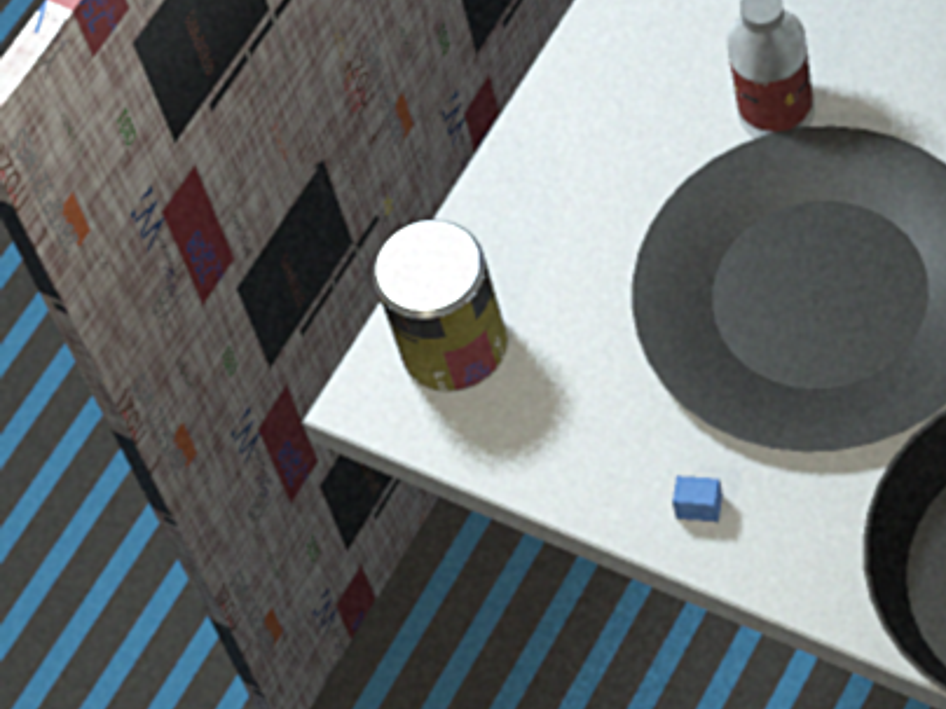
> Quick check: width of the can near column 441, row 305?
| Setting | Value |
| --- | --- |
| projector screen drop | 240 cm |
7 cm
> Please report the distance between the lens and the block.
215 cm
